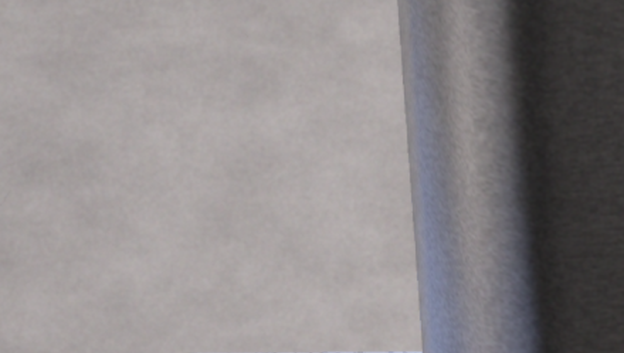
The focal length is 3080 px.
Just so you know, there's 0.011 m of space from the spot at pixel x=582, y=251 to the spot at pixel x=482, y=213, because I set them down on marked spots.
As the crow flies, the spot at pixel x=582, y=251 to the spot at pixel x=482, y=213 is 0.011 m.
